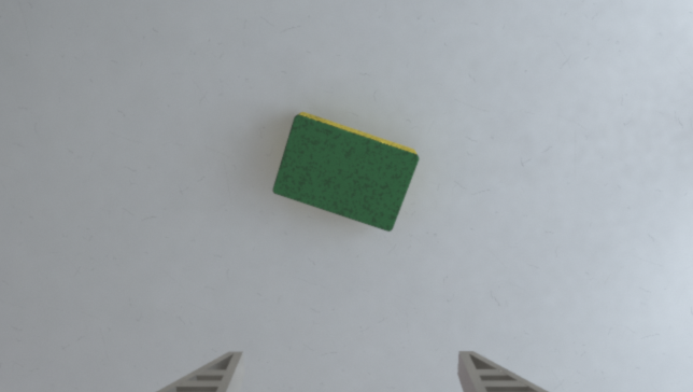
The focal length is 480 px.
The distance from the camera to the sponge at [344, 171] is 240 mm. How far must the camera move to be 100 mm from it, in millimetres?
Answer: Going by the figure you gave, it's 140 mm.
